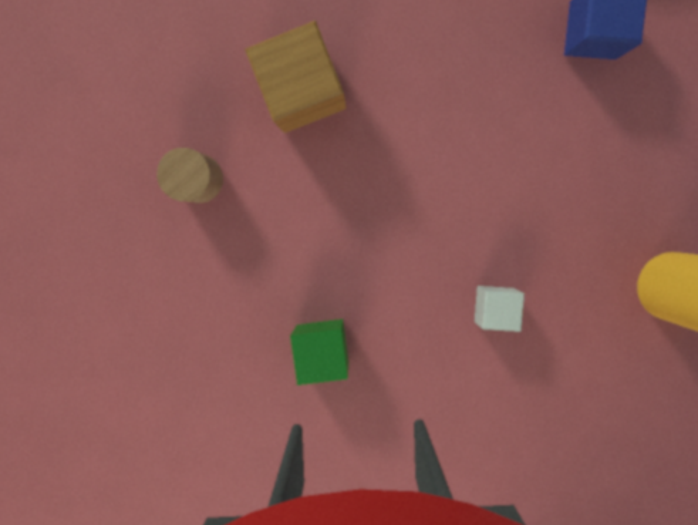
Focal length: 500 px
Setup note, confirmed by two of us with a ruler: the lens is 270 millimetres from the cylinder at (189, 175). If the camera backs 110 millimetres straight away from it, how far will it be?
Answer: 380 millimetres
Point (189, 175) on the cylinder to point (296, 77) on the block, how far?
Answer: about 78 millimetres
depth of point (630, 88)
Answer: about 284 millimetres
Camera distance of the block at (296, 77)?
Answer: about 251 millimetres
